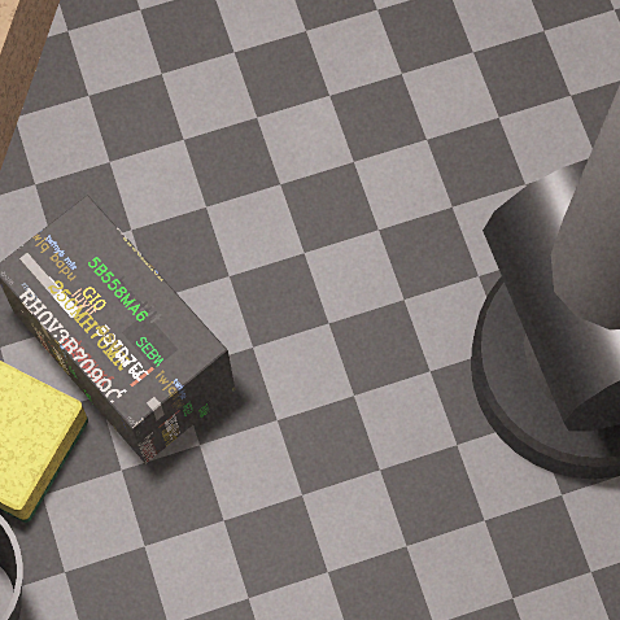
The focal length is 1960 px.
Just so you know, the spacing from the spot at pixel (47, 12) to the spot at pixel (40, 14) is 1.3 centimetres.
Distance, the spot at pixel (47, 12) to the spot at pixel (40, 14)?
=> 1.3 centimetres
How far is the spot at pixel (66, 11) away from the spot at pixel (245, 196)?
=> 16.5 centimetres
